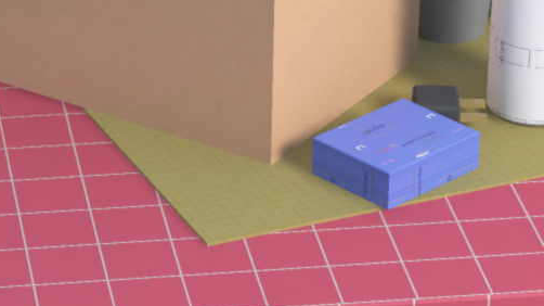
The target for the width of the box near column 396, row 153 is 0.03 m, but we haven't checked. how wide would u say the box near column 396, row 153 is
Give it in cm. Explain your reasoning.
Depth ≈ 195.7 cm
Opposite edges: (331, 181), (461, 125)
Size in pixels = √((461 − 331)² + (181 − 125)²) = 142 px
Focal length ≈ 2940 px
True size = depth × size in pixels / focal length = 195.7 × 142 / 2940 = 9.5 cm
